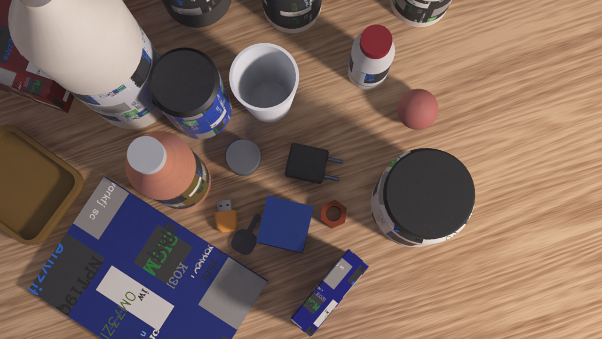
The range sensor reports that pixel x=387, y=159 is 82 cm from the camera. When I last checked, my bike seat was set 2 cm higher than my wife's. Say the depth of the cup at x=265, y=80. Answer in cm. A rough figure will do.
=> 82 cm
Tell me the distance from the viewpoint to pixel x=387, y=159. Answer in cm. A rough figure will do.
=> 82 cm
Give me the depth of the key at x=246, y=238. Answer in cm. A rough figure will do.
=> 81 cm
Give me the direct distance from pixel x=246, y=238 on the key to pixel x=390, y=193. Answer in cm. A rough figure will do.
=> 18 cm
